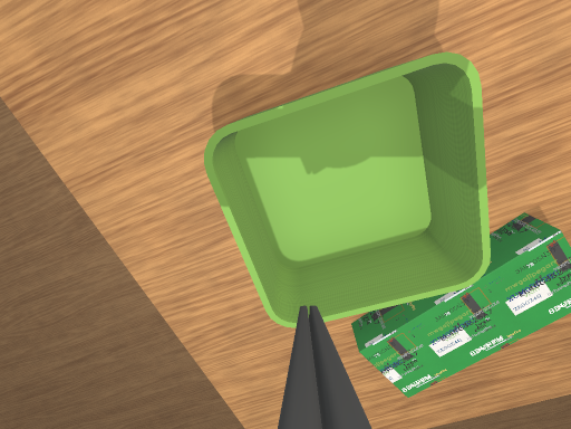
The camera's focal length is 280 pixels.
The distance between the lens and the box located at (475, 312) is 26 cm.
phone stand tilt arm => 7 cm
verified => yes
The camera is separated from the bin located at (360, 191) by 26 cm.
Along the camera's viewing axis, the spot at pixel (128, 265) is 29 cm out.
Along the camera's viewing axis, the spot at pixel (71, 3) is 21 cm out.
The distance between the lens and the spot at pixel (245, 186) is 25 cm.
